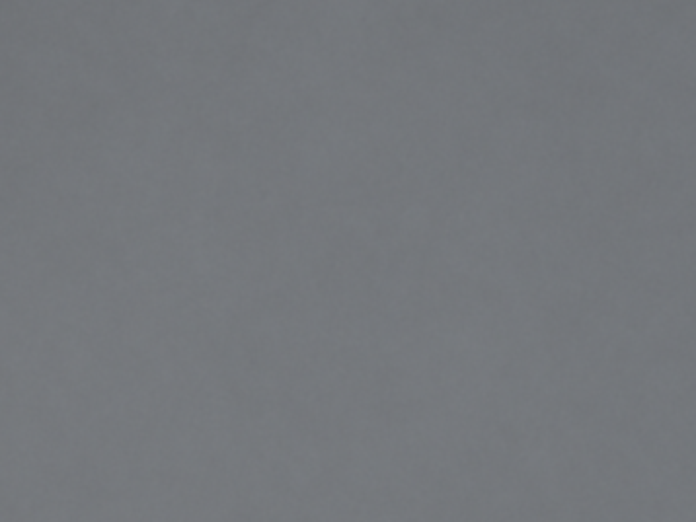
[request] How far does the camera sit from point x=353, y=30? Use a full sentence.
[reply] Point x=353, y=30 sits 24.3 centimetres from the camera.
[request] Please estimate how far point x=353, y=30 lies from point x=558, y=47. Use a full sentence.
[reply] The 3D distance between point x=353, y=30 and point x=558, y=47 comes to 5.4 centimetres.
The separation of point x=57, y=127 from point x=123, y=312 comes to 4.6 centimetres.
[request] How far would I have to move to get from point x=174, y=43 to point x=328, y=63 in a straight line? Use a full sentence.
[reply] A straight line from point x=174, y=43 to point x=328, y=63 would be 3.8 centimetres long.
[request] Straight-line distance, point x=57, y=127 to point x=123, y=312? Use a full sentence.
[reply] A straight line from point x=57, y=127 to point x=123, y=312 would be 4.6 centimetres long.
